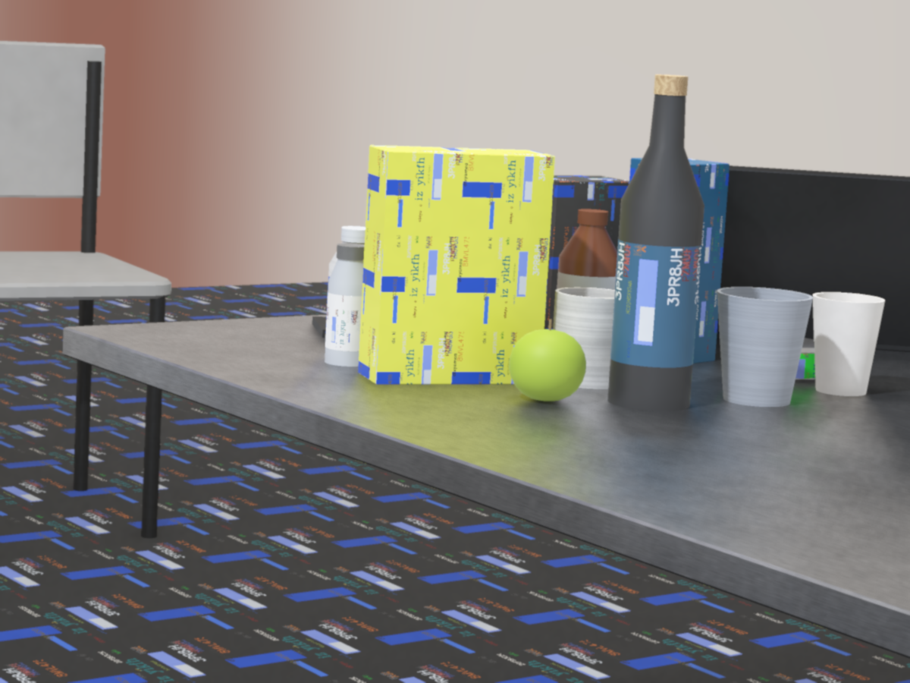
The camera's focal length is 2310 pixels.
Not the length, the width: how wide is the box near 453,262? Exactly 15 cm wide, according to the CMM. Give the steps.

Actual size: about 15.0 cm, as given
No estimate is needed, so the answer is 15.0 cm.
